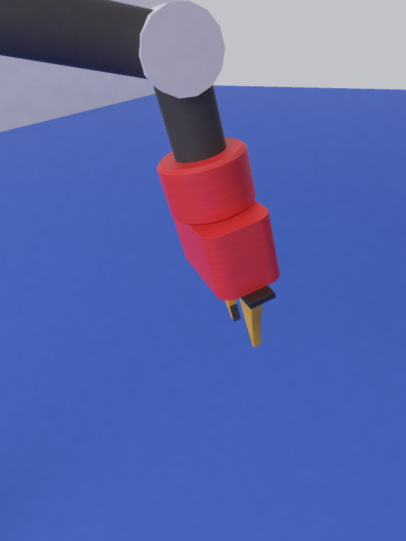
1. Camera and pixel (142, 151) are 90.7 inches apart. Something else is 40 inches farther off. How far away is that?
130.7 inches
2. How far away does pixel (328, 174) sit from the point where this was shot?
68.9 inches
